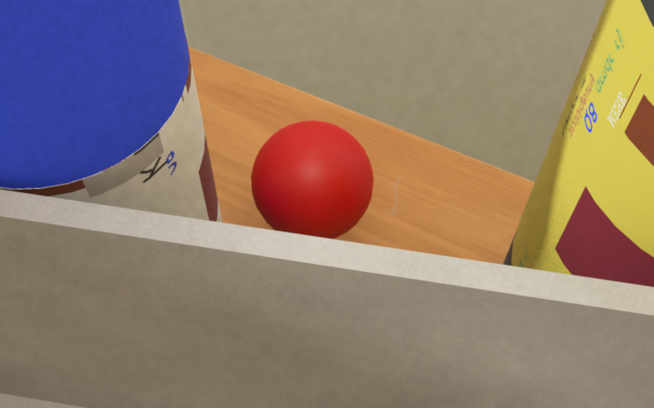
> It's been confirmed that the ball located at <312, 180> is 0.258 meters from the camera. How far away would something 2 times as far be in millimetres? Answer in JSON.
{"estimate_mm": 516}
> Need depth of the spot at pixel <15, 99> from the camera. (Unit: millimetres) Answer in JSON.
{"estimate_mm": 144}
